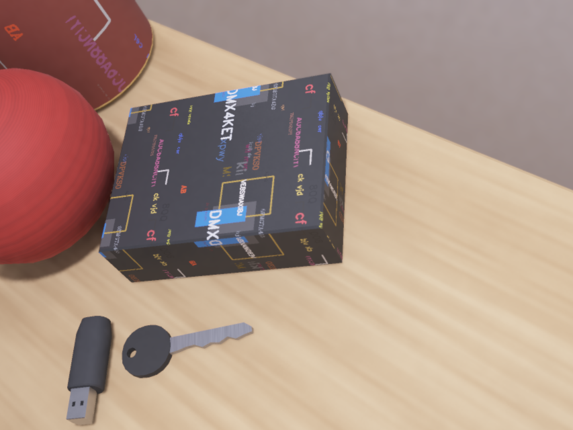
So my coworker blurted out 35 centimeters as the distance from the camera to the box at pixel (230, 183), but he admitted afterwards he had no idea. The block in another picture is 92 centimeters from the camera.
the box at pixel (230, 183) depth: 29 centimeters.
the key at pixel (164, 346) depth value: 30 centimeters.
